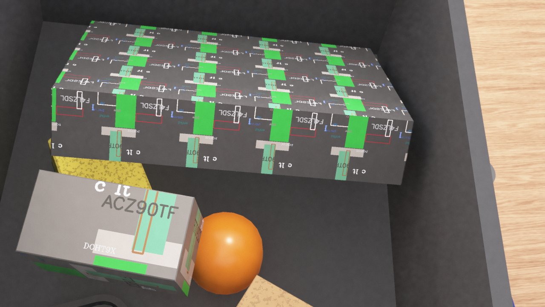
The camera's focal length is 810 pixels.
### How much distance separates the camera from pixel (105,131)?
653 mm

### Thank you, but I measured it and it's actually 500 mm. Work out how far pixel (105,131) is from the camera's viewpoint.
500 mm

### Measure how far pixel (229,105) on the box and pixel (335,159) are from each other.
77 mm

